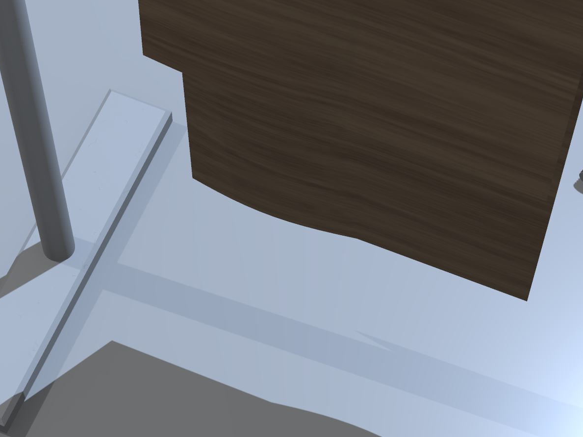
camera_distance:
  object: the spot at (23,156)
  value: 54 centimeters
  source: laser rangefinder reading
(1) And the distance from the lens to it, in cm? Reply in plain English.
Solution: The camera is 54 centimeters from the spot at (23,156).
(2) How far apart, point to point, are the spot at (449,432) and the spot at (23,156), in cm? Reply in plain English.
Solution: It comes to 15.8 centimeters.
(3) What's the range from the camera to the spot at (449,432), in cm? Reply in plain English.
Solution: Depth: 58.1 centimeters.
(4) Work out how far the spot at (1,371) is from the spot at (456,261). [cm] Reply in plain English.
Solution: I get 15.2 centimeters.
